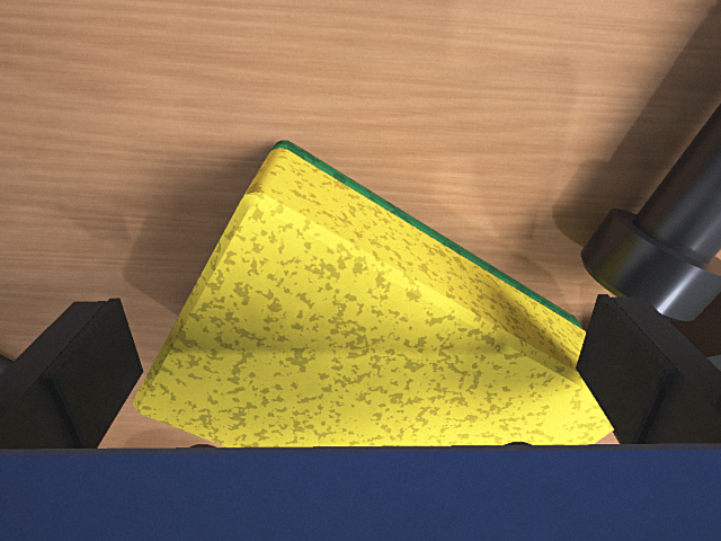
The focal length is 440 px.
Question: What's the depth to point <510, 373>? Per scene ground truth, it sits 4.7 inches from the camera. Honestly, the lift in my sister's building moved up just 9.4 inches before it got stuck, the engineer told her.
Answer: 4.7 inches.

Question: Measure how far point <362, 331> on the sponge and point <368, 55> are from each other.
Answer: About 2.9 inches.

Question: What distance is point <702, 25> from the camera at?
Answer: About 4.5 inches.

